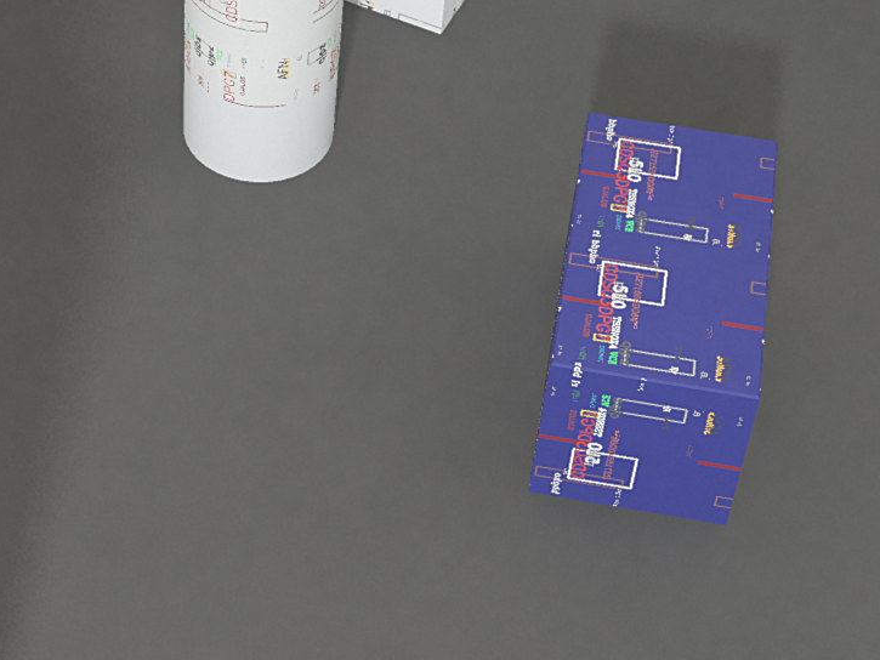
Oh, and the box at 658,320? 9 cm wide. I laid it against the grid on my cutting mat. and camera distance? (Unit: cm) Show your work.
True size ≈ 9.0 cm (given)
Edge pixels: (557, 304), (764, 335)
Size in the image = √((764 − 557)² + (335 − 304)²) = 209 px
Focal length ≈ 2480 px
Depth = focal length × true size / size in the image = 2480 × 9.0 / 209 = 106.8 cm
